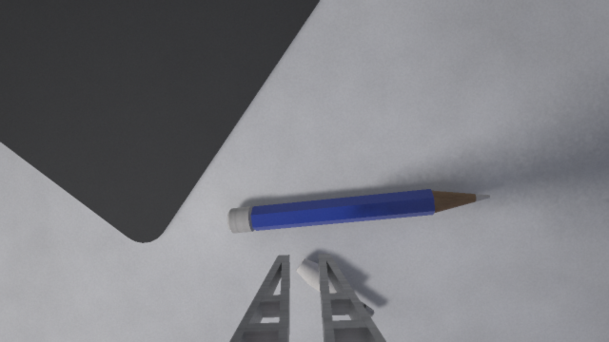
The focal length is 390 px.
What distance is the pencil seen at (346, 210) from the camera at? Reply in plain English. Roughly 14.7 cm from the viewpoint.
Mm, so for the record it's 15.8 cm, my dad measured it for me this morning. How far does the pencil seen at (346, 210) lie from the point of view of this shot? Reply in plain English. It's 15.8 cm away.
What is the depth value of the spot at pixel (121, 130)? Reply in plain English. It's 17.5 cm away.
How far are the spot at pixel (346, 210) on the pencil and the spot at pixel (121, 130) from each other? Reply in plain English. Straight line: 10.7 cm.
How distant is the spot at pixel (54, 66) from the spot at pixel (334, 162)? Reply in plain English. 13.3 cm
